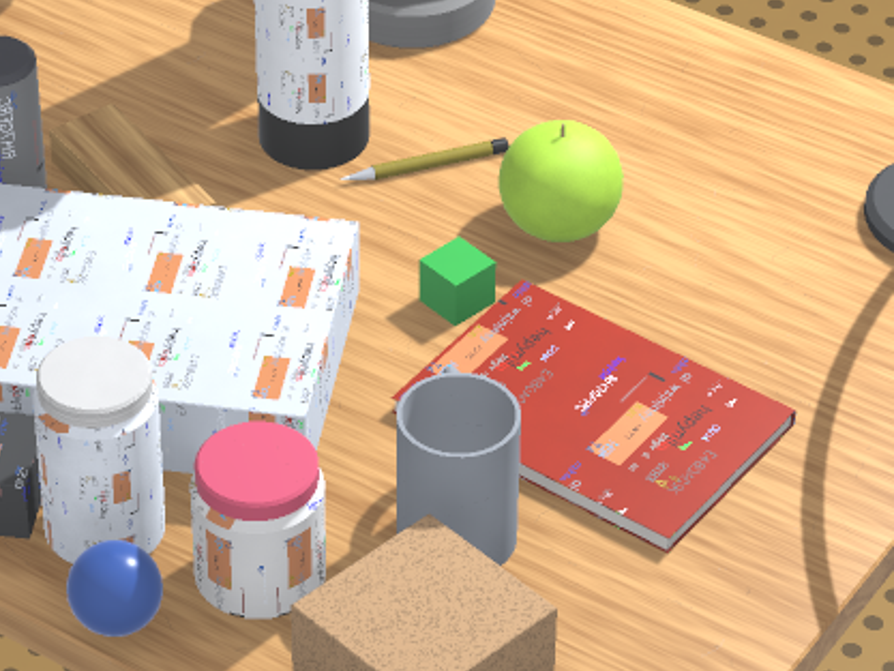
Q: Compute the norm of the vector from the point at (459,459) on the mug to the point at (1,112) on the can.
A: Around 43 cm
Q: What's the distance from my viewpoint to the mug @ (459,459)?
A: Around 209 cm
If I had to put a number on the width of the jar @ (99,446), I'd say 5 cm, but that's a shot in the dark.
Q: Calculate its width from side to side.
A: Around 7 cm
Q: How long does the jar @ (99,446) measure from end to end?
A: Around 12 cm
